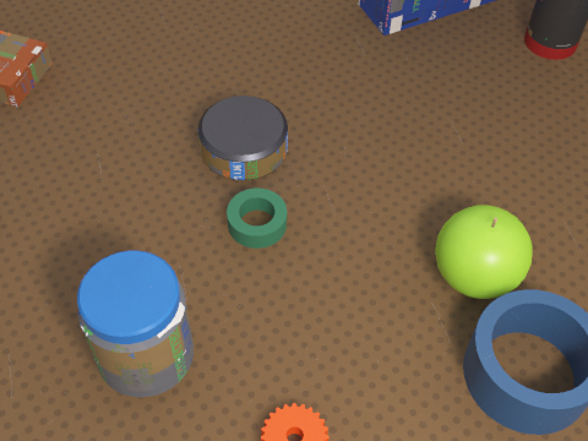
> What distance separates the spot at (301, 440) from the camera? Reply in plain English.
Around 58.2 centimetres.
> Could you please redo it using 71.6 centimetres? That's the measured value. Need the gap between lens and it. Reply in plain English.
From what you told me, 71.6 centimetres.
